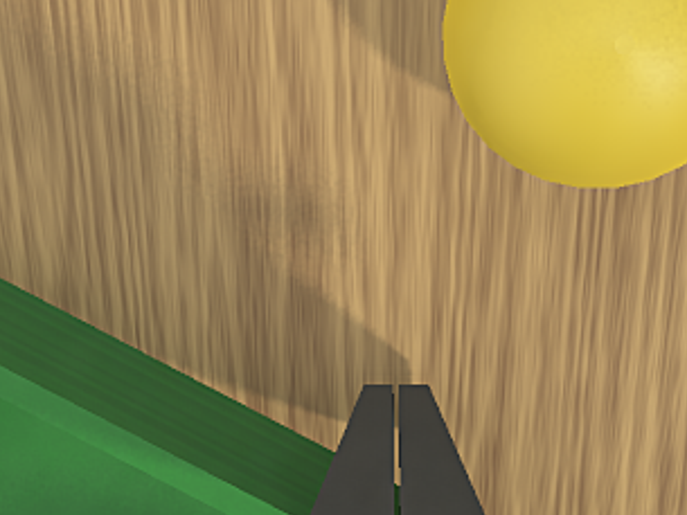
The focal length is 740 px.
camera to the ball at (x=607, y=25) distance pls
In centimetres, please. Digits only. 7.9
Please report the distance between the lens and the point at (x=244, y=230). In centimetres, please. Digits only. 14.2
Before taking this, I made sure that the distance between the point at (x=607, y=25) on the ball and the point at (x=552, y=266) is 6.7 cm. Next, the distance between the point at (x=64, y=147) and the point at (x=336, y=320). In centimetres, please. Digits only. 6.6
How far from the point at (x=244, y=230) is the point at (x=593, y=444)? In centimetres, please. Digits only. 8.6
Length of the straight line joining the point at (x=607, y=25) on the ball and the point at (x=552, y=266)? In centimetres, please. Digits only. 6.7
